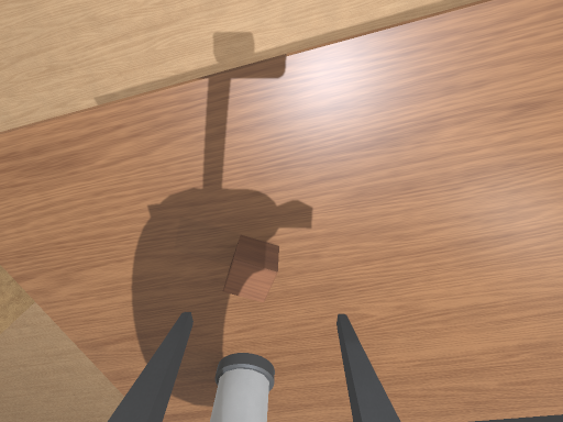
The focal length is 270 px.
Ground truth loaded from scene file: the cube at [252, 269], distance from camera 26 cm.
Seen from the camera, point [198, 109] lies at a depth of 23.3 cm.
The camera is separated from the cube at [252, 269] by 26 cm.
